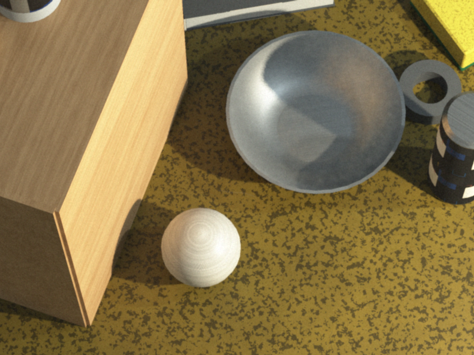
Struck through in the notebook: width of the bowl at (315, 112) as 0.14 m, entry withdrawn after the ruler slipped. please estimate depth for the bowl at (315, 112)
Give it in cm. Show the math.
Actual size ~ 15.9 cm
Opposite edges: (226, 112), (405, 112)
Size in pixels = 405 - 226 = 179 px
Focal length ~ 1730 px
Depth = focal length * actual size / size in pixels = 1730 * 15.9 / 179 = 153.7 cm
